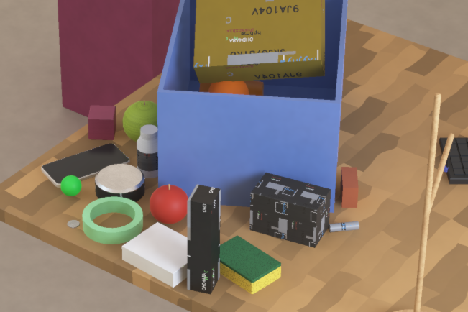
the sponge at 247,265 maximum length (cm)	10
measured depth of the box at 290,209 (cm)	269
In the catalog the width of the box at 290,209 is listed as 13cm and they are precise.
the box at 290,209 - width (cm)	13
